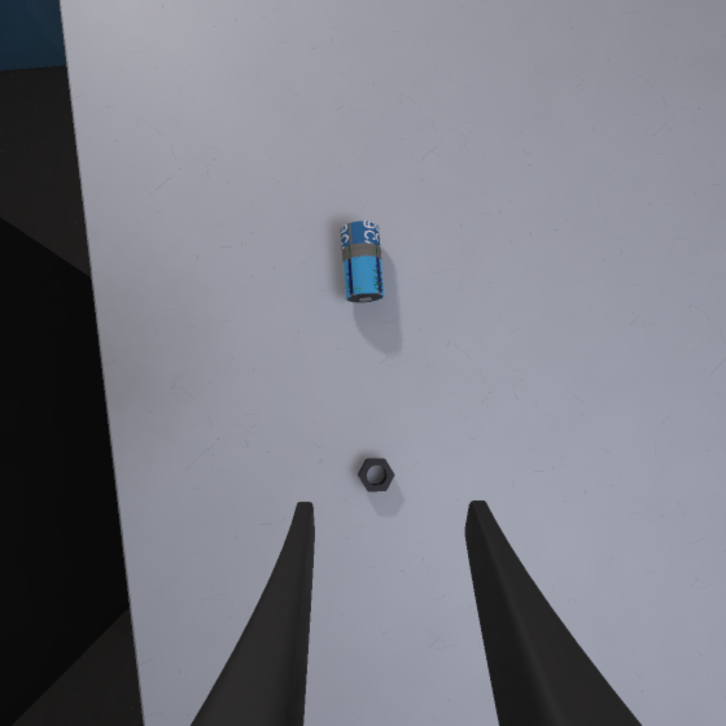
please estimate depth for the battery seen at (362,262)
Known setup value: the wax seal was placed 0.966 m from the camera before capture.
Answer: 0.409 m.
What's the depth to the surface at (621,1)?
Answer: 0.503 m.
